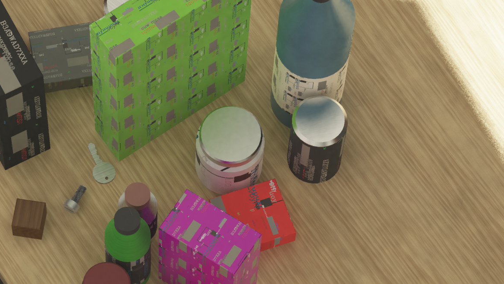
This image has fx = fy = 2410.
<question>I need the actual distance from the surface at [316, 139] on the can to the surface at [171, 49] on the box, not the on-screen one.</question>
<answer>21 cm</answer>
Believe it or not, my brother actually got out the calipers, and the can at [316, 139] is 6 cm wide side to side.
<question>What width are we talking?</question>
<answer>6 cm</answer>
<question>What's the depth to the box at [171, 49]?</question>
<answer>255 cm</answer>
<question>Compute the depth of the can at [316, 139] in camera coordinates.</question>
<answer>262 cm</answer>
